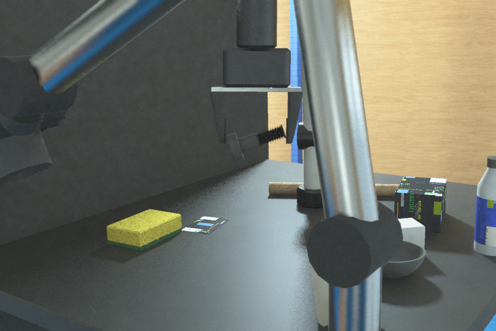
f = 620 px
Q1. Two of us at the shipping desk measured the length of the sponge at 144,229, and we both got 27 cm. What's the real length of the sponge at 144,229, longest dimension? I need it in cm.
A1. 27 cm end to end.

